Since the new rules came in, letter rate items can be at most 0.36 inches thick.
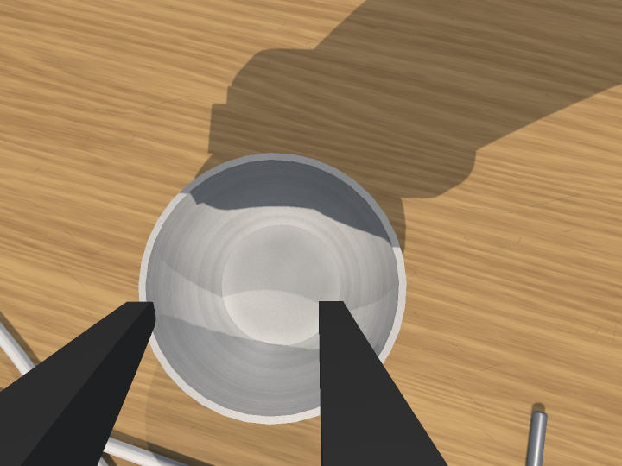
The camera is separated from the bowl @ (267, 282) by 8.8 inches.
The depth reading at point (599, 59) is 9.1 inches.
